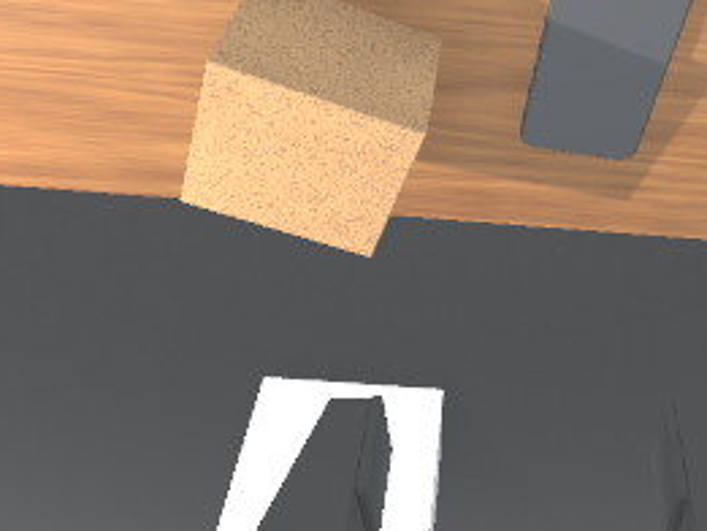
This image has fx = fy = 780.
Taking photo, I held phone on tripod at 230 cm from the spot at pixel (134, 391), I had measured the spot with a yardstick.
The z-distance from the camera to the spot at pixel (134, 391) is 230 cm.
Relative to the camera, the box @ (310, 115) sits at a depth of 38.4 cm.
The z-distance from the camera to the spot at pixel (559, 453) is 224.5 cm.
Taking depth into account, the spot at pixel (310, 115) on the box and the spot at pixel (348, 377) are 176.3 cm apart.
